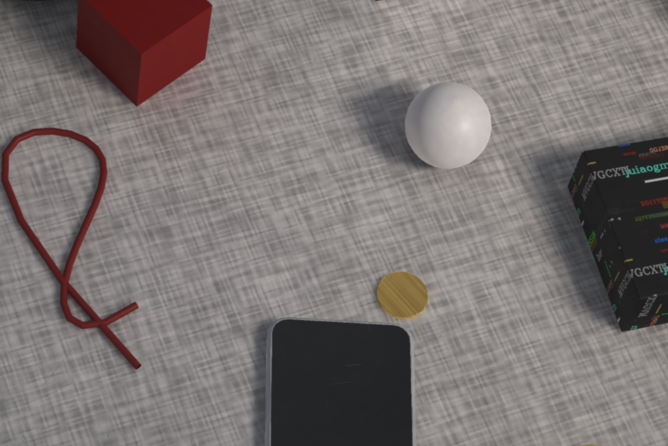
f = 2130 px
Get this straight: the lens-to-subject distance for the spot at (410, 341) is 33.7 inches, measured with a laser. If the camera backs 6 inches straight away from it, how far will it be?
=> 39.7 inches
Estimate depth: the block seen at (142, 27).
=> 34.5 inches
